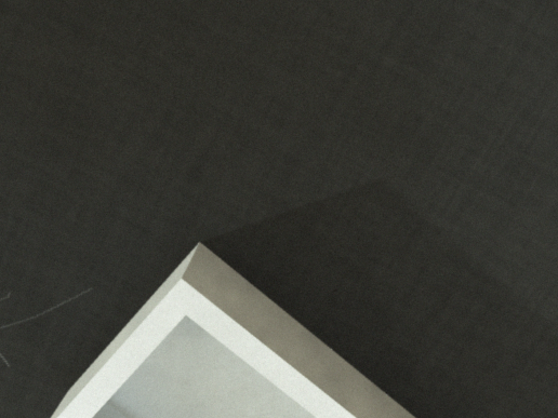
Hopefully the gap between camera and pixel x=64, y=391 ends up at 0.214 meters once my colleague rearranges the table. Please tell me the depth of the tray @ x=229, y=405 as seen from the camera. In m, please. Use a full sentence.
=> The tray @ x=229, y=405 sits 0.187 meters from the camera.
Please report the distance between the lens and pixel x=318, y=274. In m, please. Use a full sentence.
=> Pixel x=318, y=274 sits 0.178 meters from the camera.
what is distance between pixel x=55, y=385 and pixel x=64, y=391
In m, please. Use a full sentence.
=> The direct distance between pixel x=55, y=385 and pixel x=64, y=391 works out to 0.003 meters.
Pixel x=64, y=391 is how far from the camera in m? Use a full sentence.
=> The depth of pixel x=64, y=391 is 0.192 meters.
